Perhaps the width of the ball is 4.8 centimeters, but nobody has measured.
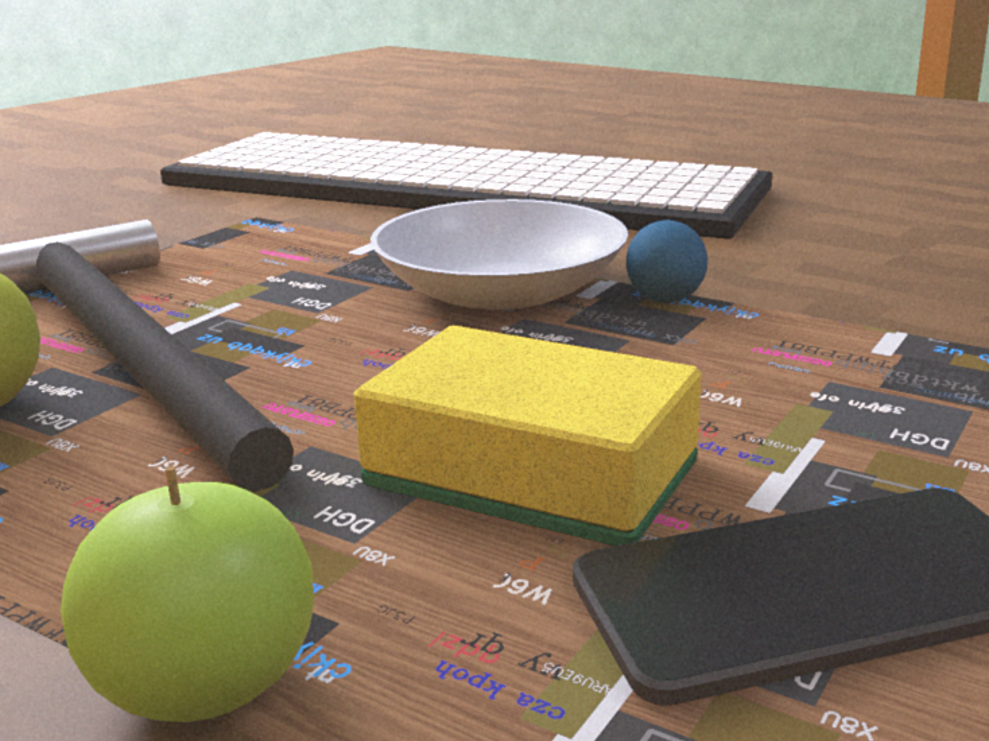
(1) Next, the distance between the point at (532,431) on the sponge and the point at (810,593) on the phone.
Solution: 10.1 centimeters
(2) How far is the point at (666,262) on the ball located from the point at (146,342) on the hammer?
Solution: 24.9 centimeters
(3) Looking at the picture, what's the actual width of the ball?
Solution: 4.1 centimeters
